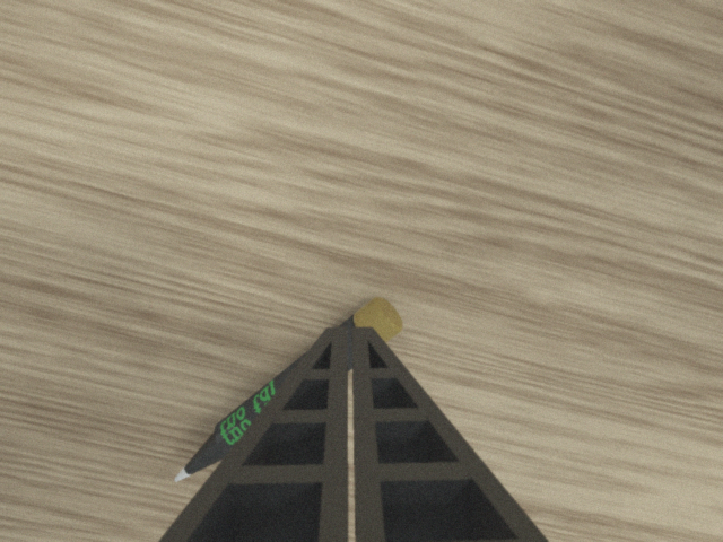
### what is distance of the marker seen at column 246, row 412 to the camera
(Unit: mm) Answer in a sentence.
The z-distance from the camera to the marker seen at column 246, row 412 is 177 millimeters.

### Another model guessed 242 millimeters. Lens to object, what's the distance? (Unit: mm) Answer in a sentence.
The marker seen at column 246, row 412 has a depth from the camera of 177 millimeters.

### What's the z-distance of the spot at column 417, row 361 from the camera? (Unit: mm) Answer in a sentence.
Along the camera's viewing axis, the spot at column 417, row 361 is 181 millimeters out.

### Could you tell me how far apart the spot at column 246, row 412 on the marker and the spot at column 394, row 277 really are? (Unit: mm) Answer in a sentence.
The 3D distance between the spot at column 246, row 412 on the marker and the spot at column 394, row 277 comes to 64 millimeters.

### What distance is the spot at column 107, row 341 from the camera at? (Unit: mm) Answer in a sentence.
In camera coordinates, the spot at column 107, row 341 has a depth of 177 millimeters.

